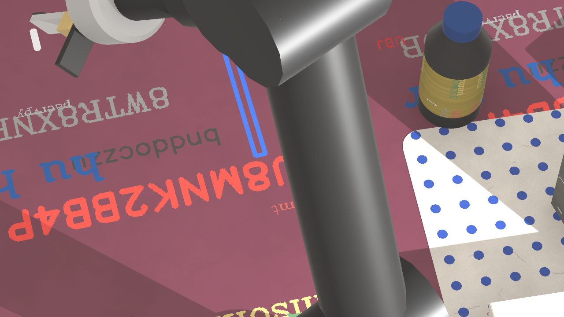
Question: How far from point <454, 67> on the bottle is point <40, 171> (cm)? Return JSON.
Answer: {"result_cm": 33.5}

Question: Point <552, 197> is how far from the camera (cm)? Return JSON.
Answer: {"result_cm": 157.9}

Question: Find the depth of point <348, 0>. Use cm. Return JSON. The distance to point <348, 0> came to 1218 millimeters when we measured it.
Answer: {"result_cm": 121.8}

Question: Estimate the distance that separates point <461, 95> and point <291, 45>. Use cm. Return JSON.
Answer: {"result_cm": 52.4}

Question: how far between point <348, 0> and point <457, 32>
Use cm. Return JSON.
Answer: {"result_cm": 44.6}

